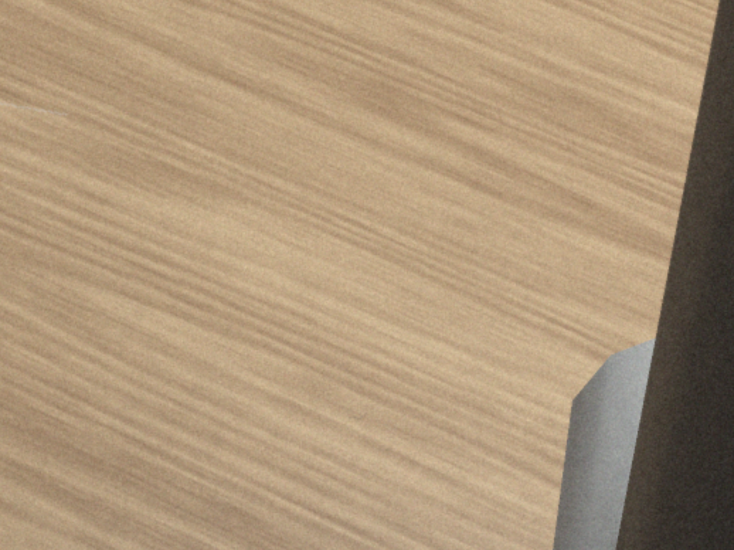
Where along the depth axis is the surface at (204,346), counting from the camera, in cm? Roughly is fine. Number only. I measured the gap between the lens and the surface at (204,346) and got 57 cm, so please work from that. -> 57
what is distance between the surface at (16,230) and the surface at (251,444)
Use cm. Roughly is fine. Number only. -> 10
